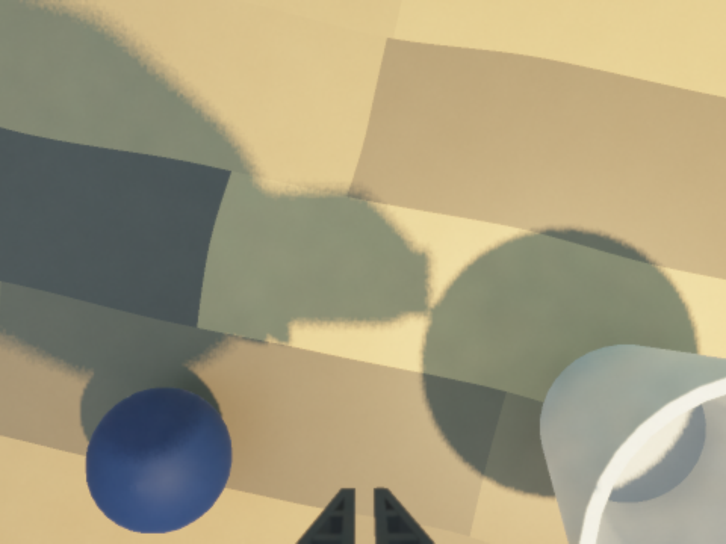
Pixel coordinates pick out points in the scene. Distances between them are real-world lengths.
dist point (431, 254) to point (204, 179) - 78 mm
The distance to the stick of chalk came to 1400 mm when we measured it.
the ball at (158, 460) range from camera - 172 mm
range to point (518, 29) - 198 mm
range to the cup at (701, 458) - 203 mm
